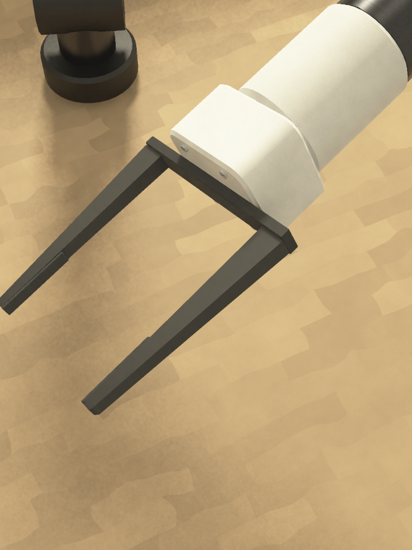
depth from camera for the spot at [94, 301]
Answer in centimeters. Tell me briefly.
The depth of the spot at [94, 301] is 74.9cm.

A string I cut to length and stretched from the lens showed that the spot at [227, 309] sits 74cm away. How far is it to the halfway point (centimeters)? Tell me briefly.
That comes to 37cm.

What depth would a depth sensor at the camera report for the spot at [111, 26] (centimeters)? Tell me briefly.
Seen from the camera, the spot at [111, 26] lies at a depth of 80.3cm.

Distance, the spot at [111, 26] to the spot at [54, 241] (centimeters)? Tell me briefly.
The spot at [111, 26] and the spot at [54, 241] are 40cm apart.

